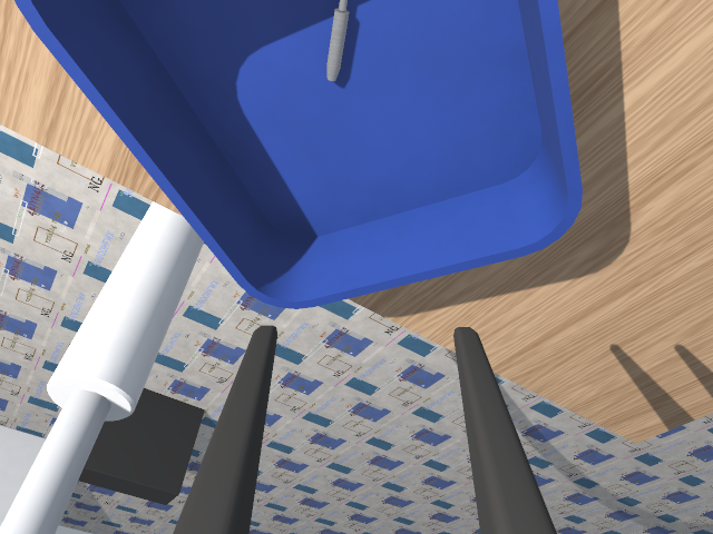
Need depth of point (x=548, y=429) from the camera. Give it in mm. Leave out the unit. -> 2409
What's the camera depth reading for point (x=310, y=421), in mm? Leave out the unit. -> 2474
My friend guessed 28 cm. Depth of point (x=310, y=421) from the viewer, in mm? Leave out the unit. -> 2474
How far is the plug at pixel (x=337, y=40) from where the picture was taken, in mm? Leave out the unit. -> 270
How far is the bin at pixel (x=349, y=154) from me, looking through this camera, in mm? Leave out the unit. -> 327
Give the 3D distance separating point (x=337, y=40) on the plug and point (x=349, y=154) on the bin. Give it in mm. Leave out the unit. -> 75
